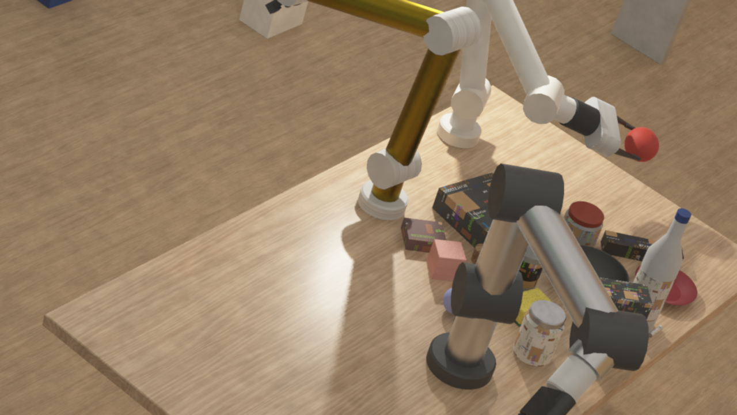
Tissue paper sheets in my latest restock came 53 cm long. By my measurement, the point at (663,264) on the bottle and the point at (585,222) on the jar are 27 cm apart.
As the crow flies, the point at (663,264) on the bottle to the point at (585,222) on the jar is 27 cm.
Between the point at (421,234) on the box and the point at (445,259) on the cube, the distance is 12 cm.
